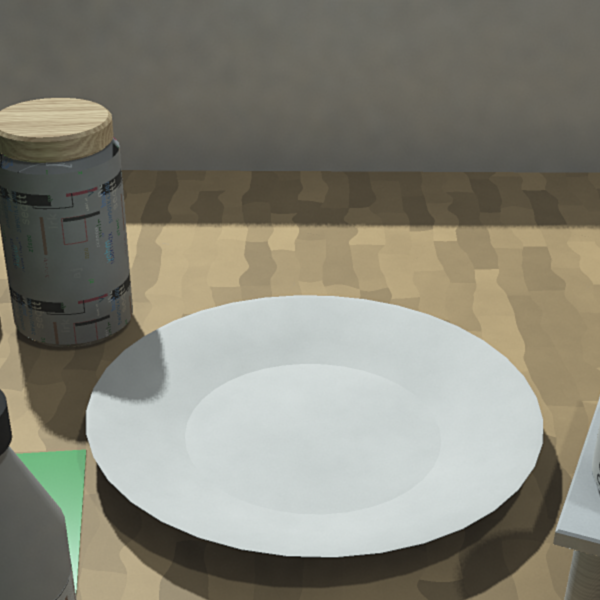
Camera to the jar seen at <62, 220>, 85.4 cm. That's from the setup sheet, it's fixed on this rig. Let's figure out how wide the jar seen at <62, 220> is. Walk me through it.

Distance = 85.4 cm (as stated)
Edge pixels: (0, 228), (124, 216)
Apparent size = sqrt((124 - 0)**2 + (228 - 216)**2) = 125 px
Focal length ~ 1100 px
Actual size = distance * apparent size / focal length = 85.4 * 125 / 1100 = 9.7 cm
